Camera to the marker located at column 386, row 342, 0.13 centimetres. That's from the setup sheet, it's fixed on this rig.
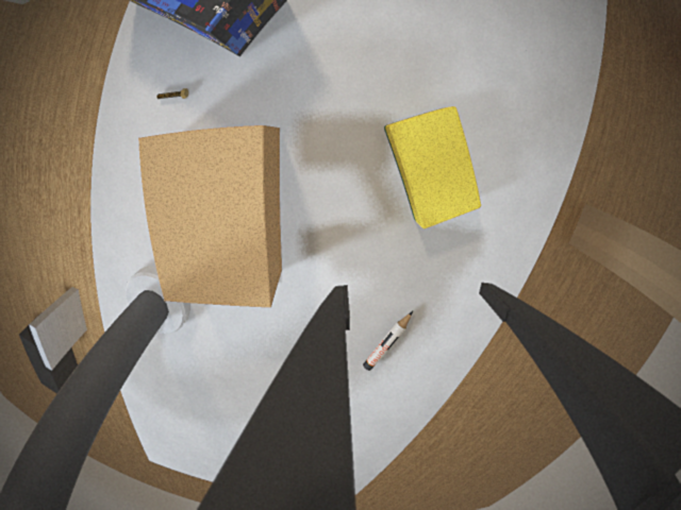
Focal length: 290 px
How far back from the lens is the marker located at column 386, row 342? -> That 0.13 centimetres doesn't fit this picture. I'd estimate 34 centimetres.
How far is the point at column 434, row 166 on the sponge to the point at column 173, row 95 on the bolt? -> 26 centimetres.
